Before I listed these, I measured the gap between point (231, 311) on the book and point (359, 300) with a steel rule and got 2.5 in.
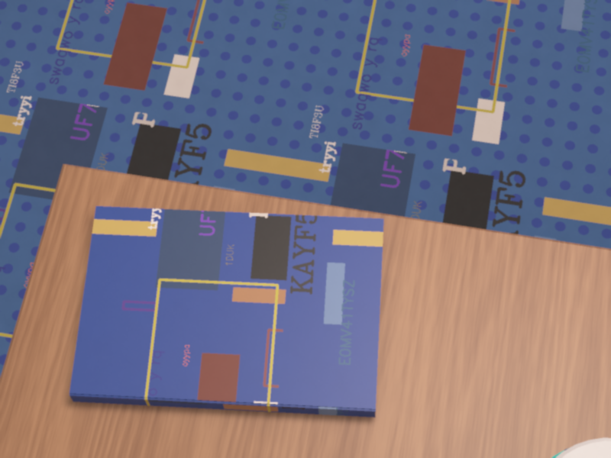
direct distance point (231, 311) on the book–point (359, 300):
2.5 in.
